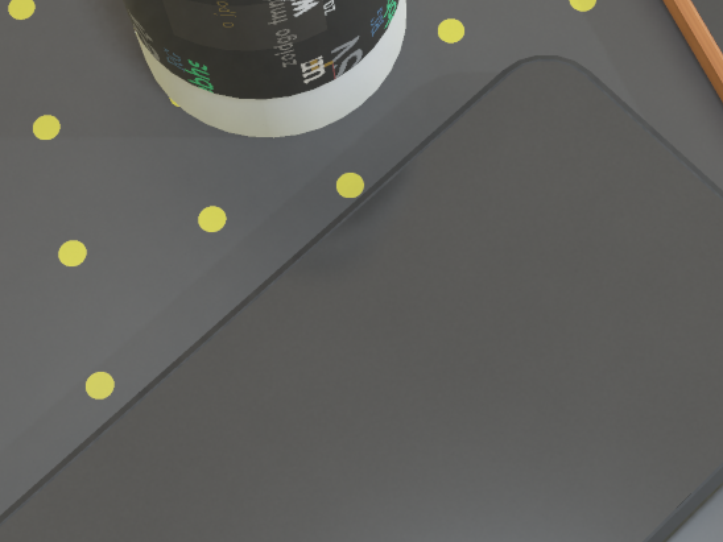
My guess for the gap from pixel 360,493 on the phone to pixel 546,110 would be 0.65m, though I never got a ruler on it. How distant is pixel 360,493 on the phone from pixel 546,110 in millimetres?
72
